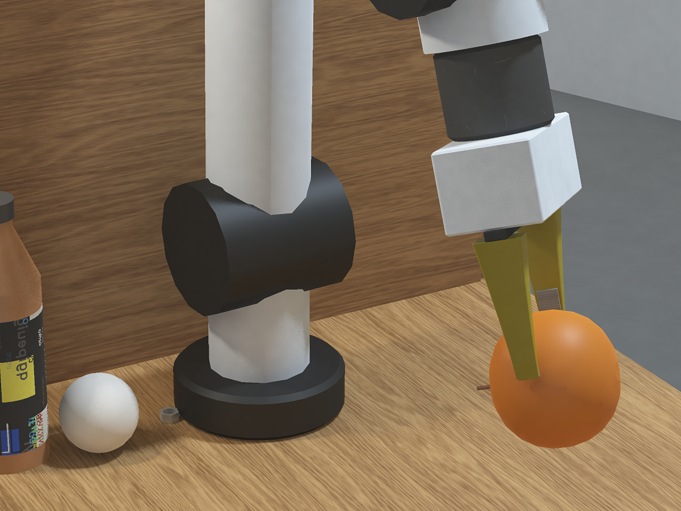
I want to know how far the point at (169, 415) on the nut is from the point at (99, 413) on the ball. 0.08 m
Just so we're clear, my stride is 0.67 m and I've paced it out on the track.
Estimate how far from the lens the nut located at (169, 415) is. 1.56 m
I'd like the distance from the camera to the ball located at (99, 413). 1.49 m
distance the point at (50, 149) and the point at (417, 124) 0.32 m
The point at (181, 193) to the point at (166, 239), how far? 0.05 m
